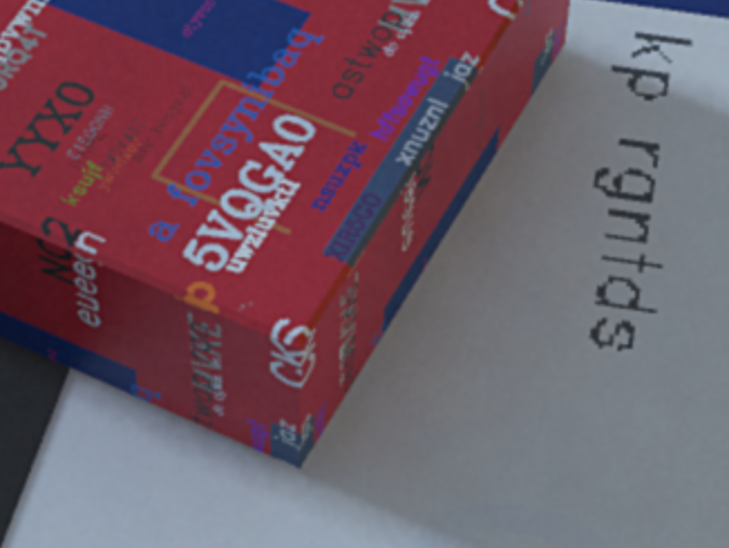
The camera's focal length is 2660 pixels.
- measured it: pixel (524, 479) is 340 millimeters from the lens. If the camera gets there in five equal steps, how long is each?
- 68 millimeters
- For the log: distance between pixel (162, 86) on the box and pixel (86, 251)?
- 28 millimeters
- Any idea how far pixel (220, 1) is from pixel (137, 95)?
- 19 millimeters
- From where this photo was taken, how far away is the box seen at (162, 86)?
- 341 millimeters
